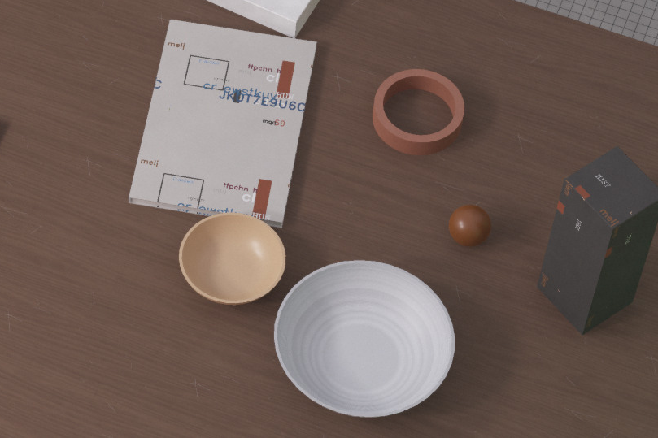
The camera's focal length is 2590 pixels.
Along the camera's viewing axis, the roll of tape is 2.7 meters out.
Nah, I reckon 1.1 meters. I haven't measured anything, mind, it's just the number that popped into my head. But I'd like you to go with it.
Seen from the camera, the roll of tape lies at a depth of 2.7 meters.
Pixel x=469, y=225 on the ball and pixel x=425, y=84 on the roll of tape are 0.2 meters apart.
